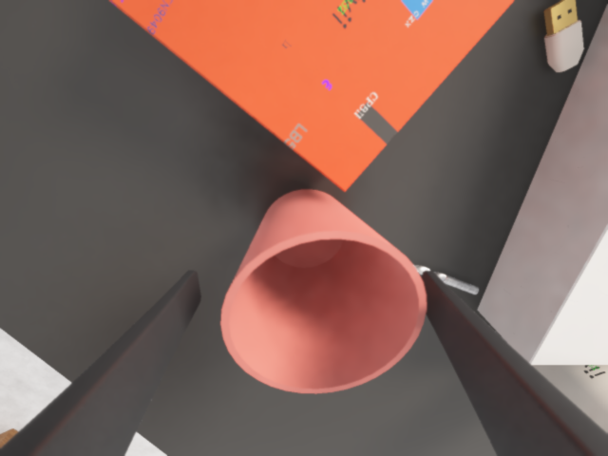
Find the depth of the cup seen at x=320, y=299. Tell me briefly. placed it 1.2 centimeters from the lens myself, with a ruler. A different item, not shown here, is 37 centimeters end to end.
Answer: It looks closer to 17.6 centimeters, so I'd double-check that 1.2 centimeters.
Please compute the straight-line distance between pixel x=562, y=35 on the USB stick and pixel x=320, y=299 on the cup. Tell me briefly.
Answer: It comes to 18.5 centimeters.
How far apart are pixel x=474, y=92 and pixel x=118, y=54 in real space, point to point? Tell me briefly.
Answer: It's about 18.6 centimeters.
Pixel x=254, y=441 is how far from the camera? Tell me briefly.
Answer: About 28 centimeters from the camera.
